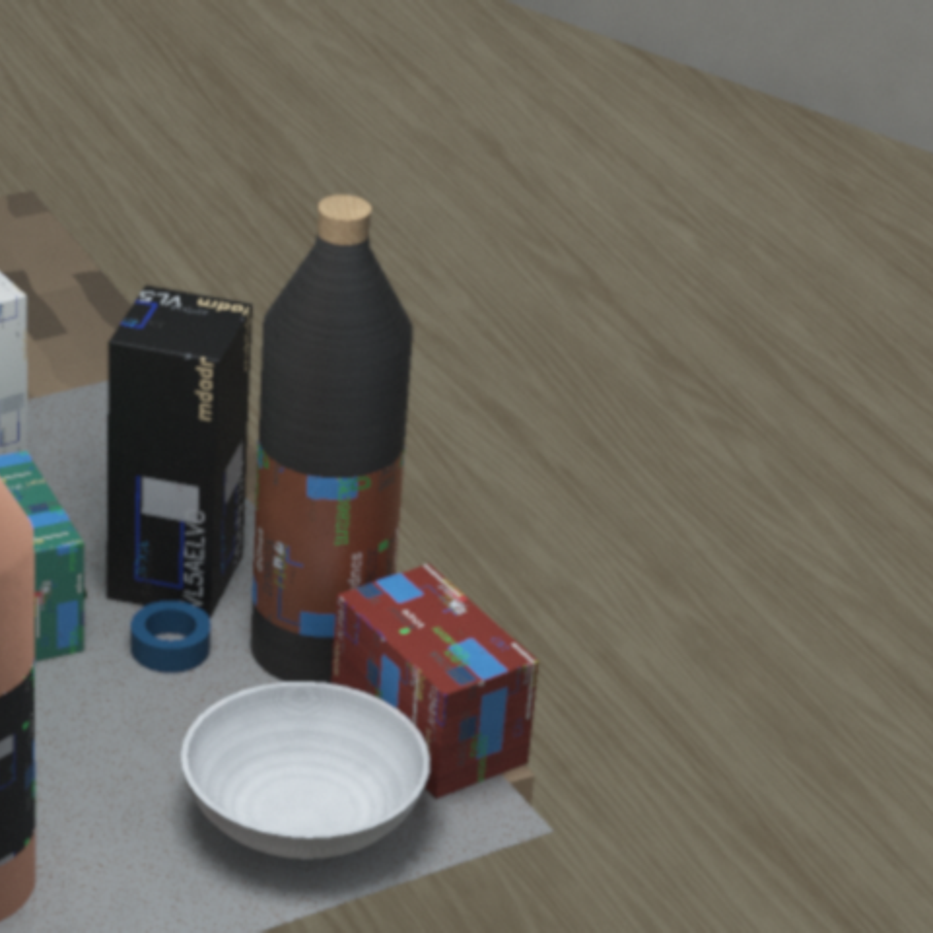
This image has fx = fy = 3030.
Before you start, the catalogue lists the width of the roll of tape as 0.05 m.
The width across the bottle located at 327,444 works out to 0.09 m.
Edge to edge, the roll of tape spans 0.05 m.
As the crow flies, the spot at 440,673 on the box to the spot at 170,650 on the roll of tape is 0.2 m.
